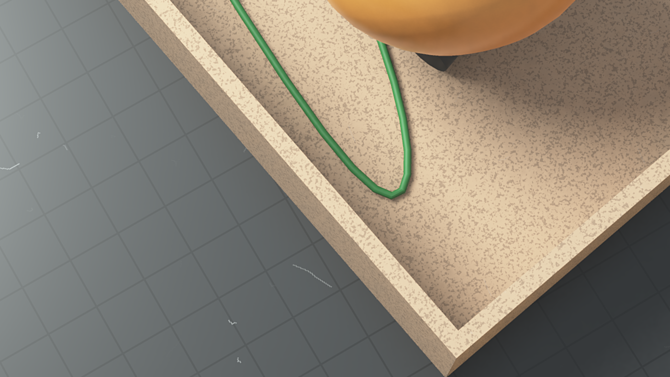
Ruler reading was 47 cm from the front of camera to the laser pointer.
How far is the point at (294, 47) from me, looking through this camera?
85 cm
